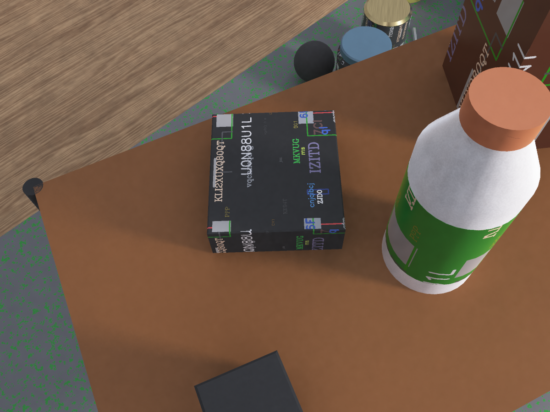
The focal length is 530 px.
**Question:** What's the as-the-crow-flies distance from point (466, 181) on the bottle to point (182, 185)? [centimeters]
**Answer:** 18.7 cm

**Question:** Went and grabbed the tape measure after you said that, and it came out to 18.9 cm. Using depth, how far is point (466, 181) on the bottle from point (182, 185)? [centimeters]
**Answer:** 18.9 cm

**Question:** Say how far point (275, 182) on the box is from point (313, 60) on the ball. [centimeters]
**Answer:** 57.7 cm

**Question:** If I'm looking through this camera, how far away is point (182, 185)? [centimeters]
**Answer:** 34.5 cm

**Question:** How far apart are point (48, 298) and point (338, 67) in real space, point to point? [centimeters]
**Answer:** 52.3 cm

